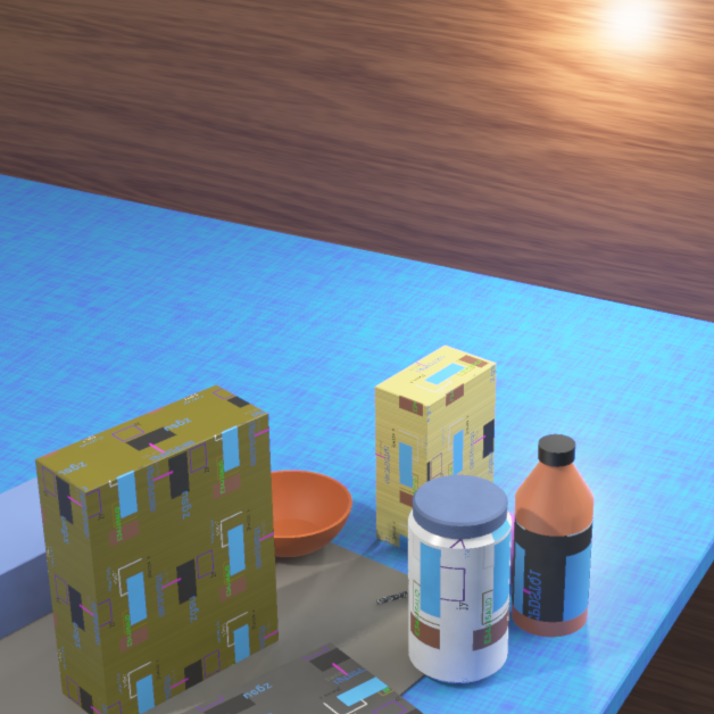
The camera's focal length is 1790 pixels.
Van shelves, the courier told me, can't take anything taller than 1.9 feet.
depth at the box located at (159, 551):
4.4 feet
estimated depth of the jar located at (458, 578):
4.4 feet
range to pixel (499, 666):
4.6 feet
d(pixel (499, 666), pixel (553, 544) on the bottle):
0.3 feet
